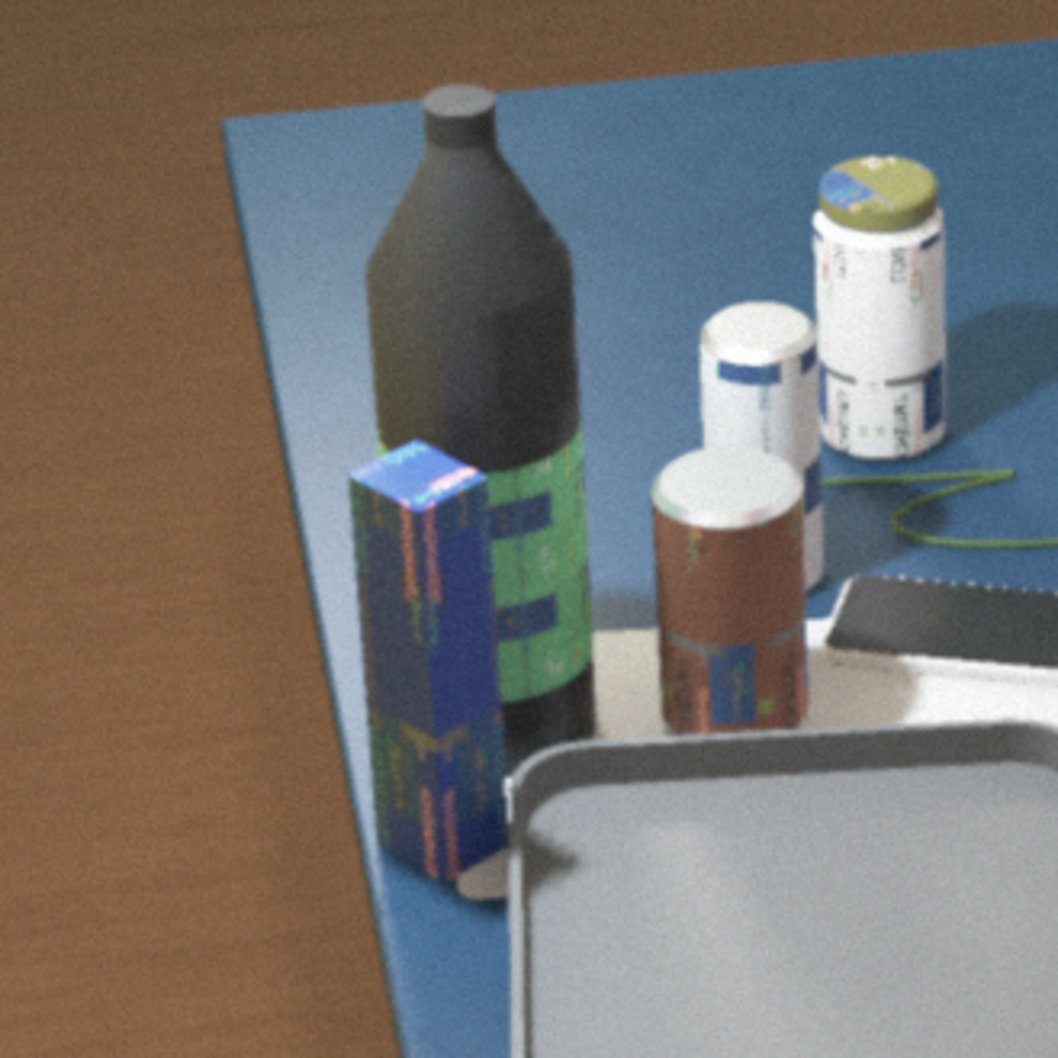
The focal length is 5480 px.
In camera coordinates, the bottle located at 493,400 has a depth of 7.6 ft.
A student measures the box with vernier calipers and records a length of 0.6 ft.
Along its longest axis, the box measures 0.6 ft.
